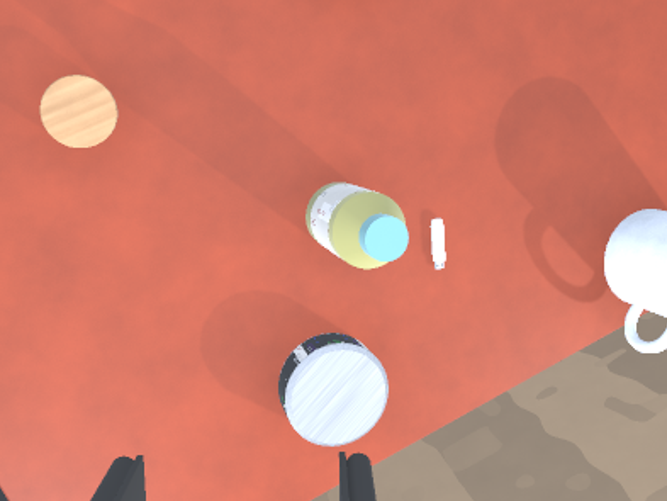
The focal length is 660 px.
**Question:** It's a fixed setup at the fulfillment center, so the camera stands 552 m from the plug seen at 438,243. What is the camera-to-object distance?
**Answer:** It looks closer to 552 mm, so I'd double-check that 552 m.

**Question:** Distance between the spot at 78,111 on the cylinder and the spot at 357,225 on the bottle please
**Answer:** 203 mm

